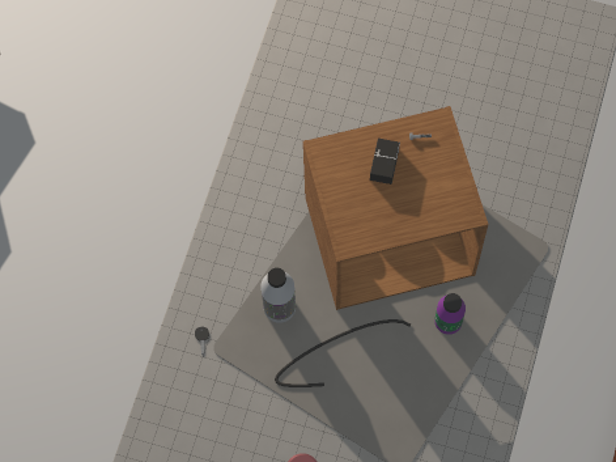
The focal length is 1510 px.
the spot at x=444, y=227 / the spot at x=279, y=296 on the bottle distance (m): 0.3
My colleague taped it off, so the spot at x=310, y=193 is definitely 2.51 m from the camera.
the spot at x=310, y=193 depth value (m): 2.51
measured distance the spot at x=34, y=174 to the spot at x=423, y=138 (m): 1.42
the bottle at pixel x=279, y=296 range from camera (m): 2.45
